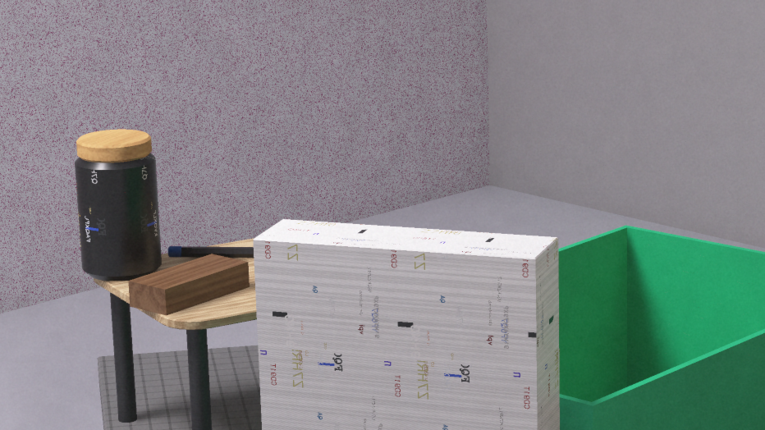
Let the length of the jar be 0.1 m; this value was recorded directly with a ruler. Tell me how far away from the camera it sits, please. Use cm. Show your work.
Actual size ≈ 10.0 cm (your figure)
Opposite edges: (113, 129), (122, 280)
Size in the image = √((122 − 113)² + (280 − 129)²) = 151 px
Focal length ≈ 2430 px
Depth = focal length × actual size / size in the image = 2430 × 10.0 / 151 = 160.9 cm
